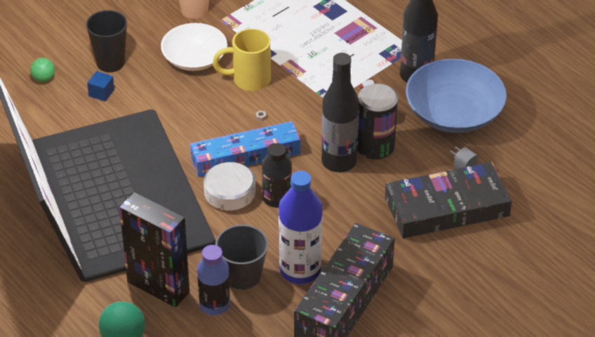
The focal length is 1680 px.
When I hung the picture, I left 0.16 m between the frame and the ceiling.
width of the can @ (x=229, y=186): 0.08 m
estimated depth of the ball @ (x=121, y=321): 2.53 m
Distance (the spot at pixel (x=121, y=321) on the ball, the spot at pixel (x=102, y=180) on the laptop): 0.35 m
